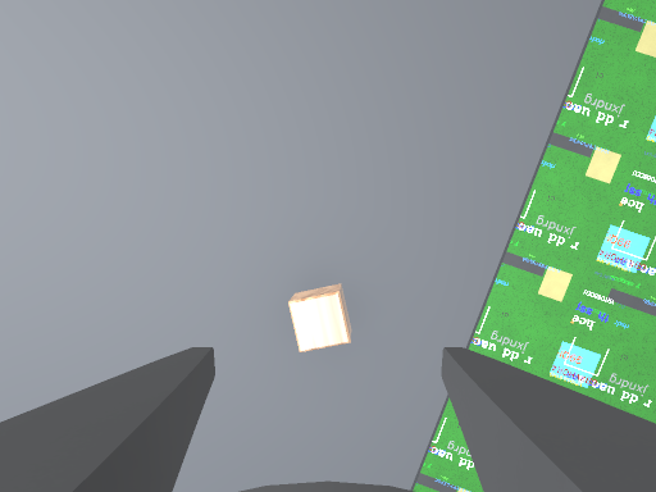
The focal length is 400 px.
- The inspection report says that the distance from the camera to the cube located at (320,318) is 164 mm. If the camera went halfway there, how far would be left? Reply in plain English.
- That comes to 82 mm.
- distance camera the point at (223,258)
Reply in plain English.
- That's 188 mm.
